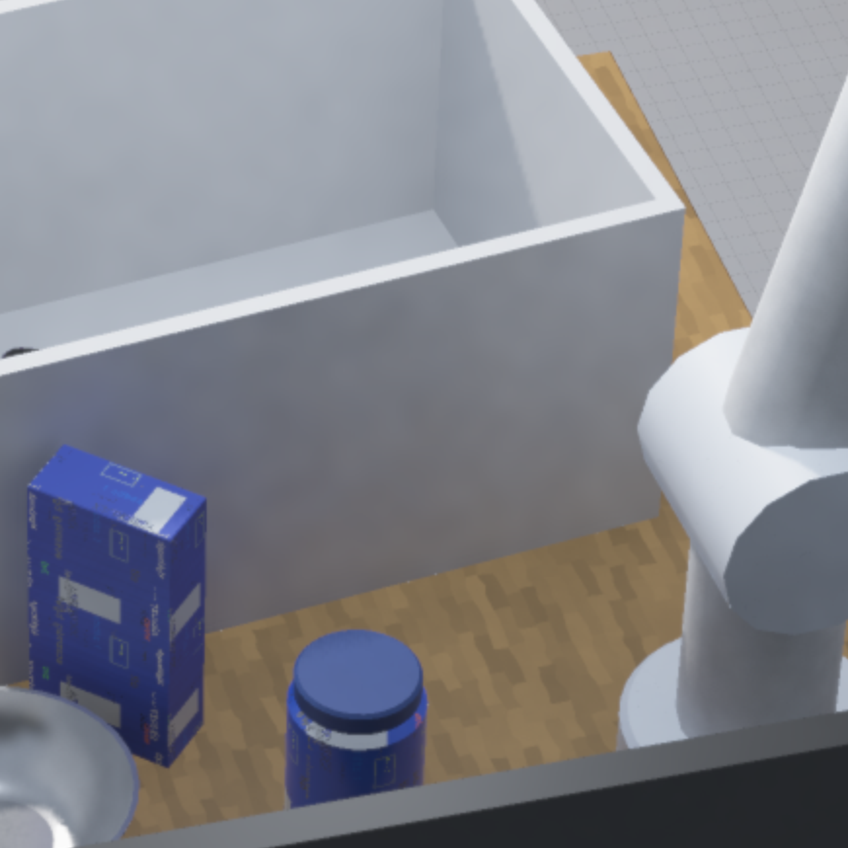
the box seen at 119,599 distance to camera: 2.84m.
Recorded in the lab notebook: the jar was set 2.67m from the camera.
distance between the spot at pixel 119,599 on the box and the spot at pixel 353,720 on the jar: 0.15m.
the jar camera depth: 2.67m.
